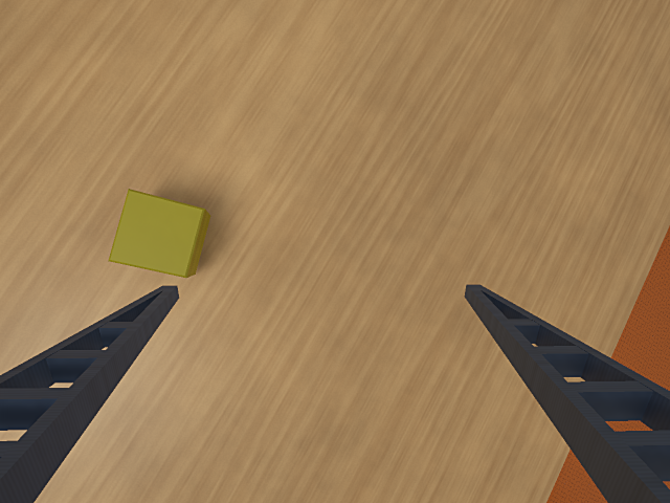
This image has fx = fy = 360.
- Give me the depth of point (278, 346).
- roughly 245 millimetres
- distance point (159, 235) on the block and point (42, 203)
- roughly 84 millimetres
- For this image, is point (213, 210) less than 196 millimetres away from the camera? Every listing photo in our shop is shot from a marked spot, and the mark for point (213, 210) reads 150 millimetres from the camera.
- yes
